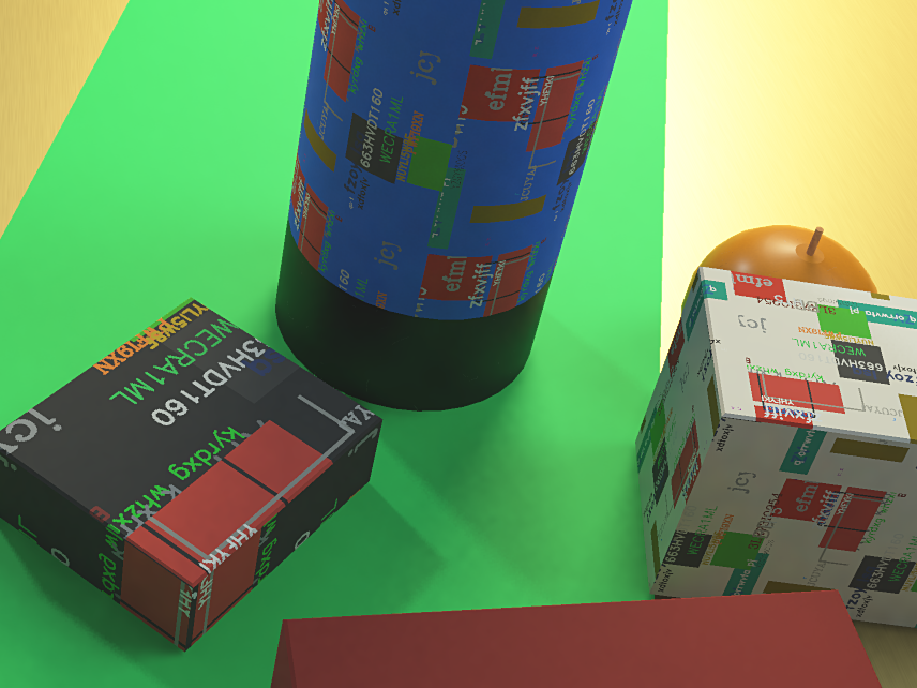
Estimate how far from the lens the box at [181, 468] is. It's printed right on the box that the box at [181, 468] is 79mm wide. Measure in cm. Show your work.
True size = 7.9 cm (your figure)
Endpoints: (71, 381), (297, 545)
Size in pixels = sqrt((297 - 71)**2 + (545 - 381)**2) = 279 px
Focal length ~ 1620 px
Depth = focal length * true size / size in pixels = 1620 * 7.9 / 279 = 45.9 cm
